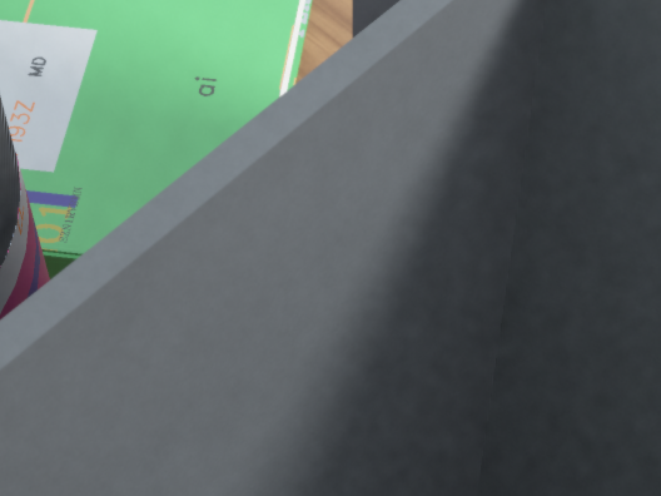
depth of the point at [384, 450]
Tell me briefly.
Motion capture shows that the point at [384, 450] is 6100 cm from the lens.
That 6100 cm doesn't fit this picture. I'd estimate 27.3 cm.
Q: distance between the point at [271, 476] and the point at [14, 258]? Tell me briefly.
The distance is about 5.7 cm.
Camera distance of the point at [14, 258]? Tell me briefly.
The point at [14, 258] sits about 26.2 cm away.
